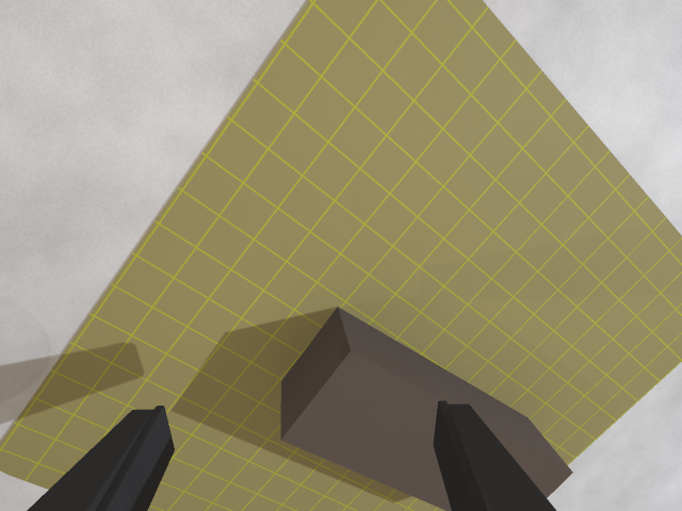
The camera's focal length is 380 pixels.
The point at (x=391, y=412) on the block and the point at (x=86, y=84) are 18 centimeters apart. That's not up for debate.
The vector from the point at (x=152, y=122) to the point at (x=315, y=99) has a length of 7 centimeters.
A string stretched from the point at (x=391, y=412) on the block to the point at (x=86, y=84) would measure 18 centimeters.
